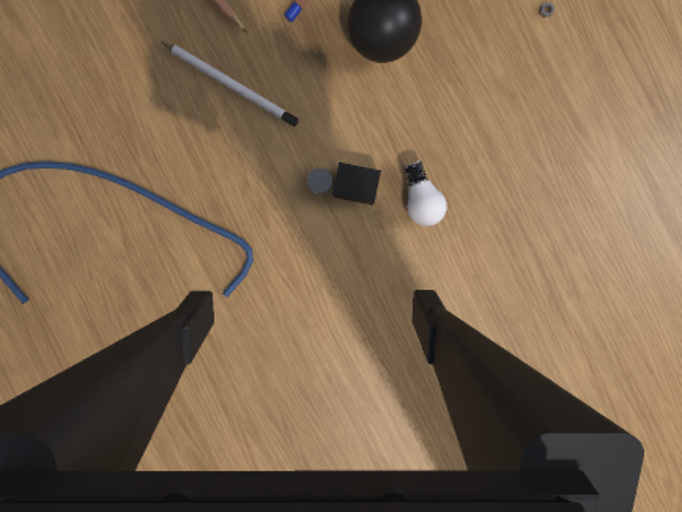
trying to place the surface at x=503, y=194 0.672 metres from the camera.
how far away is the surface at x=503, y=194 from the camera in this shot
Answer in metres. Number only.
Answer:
0.362
